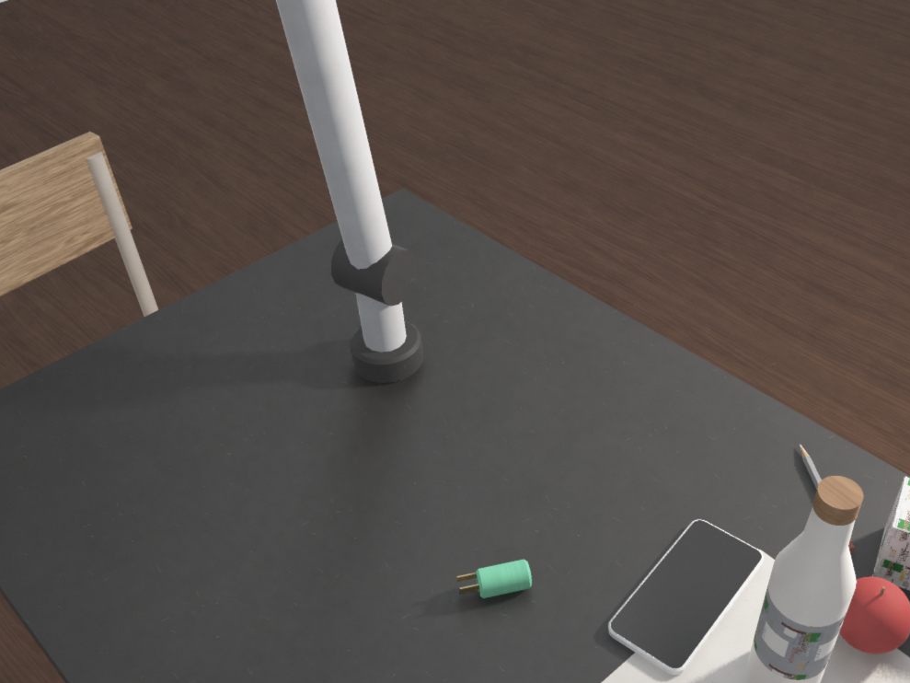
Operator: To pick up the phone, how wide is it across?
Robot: 0.075 meters
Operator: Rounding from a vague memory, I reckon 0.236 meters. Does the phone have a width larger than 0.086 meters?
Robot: No
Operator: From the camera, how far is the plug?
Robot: 0.844 meters
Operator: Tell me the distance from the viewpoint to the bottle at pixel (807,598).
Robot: 0.683 meters
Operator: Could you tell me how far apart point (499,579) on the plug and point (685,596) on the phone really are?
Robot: 0.167 meters
